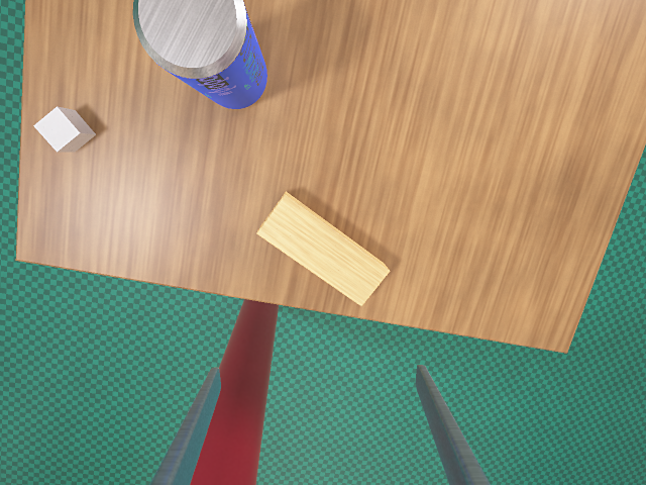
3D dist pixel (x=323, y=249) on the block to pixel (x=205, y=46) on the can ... 0.178 meters
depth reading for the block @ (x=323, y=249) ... 0.316 meters
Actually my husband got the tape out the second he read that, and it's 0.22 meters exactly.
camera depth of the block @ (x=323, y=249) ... 0.22 meters
